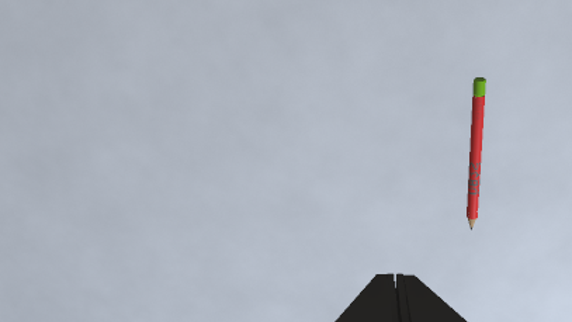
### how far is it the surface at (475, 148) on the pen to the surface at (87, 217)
29.5 centimetres

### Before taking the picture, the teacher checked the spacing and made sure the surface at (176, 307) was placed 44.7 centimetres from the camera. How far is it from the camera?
44.7 centimetres

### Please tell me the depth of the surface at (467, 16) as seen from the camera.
31.2 centimetres

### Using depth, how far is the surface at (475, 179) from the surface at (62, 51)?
29 centimetres

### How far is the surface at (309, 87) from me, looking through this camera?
34.9 centimetres

